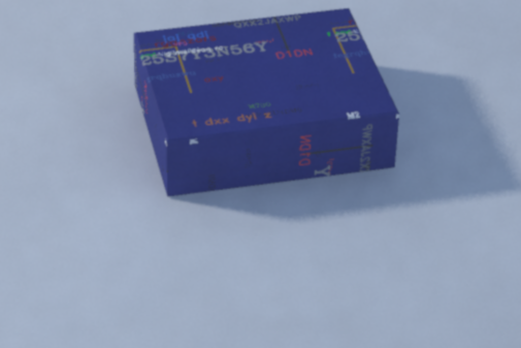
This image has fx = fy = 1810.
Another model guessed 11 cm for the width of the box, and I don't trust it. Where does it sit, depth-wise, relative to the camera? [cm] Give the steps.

True size ≈ 9.2 cm
Opposite edges: (144, 115), (385, 84)
Apparent size = √((385 - 144)² + (115 - 84)²) = 243 px
Depth = focal length × true size / apparent size = 1810 × 9.2 / 243 = 68.5 cm
